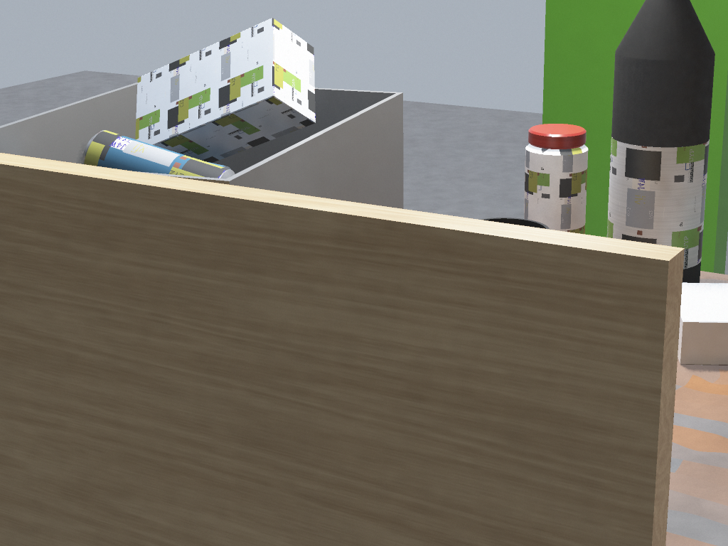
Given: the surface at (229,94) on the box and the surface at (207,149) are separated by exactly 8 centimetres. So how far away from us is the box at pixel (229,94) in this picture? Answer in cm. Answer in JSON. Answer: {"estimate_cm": 130.8}
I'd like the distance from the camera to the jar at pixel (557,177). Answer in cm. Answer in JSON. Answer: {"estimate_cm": 139.3}
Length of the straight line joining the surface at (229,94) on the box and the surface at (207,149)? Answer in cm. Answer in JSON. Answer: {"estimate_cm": 8}
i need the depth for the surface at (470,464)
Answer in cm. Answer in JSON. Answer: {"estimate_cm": 64.4}
